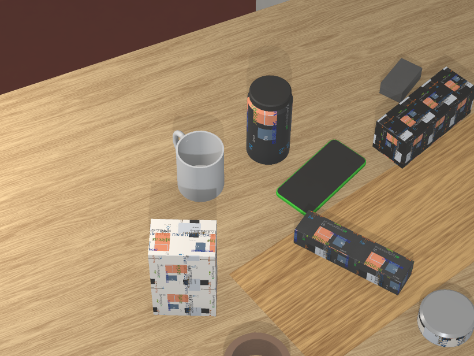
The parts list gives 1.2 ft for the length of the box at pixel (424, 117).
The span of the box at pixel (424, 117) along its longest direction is 1.2 ft.
